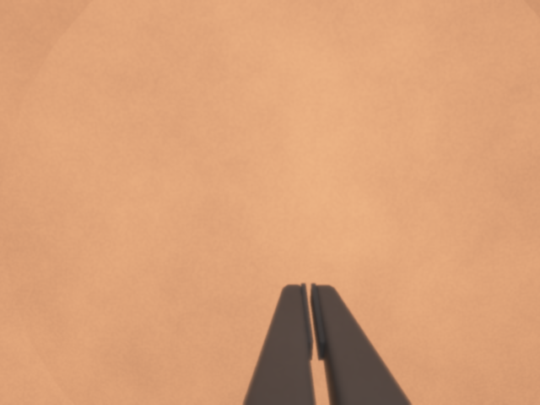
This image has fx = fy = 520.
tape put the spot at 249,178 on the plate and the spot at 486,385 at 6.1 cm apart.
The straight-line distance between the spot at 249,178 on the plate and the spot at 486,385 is 6.1 cm.
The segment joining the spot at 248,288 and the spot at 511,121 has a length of 5.6 cm.
